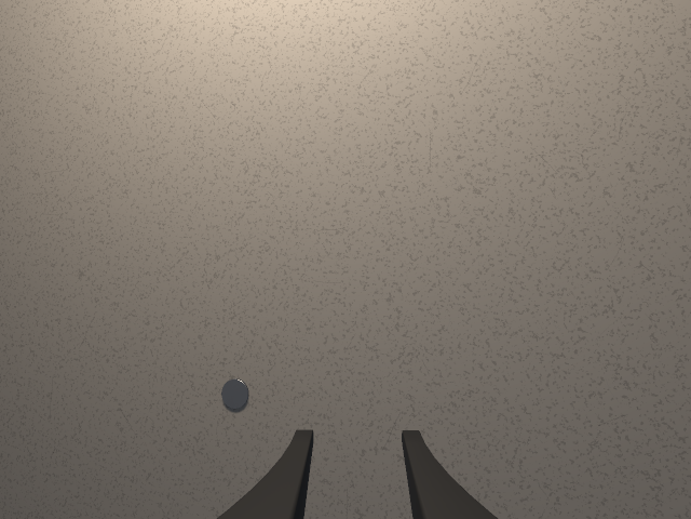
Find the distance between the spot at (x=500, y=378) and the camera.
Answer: About 9.8 inches
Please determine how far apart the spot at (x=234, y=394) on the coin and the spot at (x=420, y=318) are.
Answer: About 6.5 inches
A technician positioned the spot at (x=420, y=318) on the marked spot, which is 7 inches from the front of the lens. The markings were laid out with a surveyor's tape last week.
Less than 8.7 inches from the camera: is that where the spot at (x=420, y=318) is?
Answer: Yes
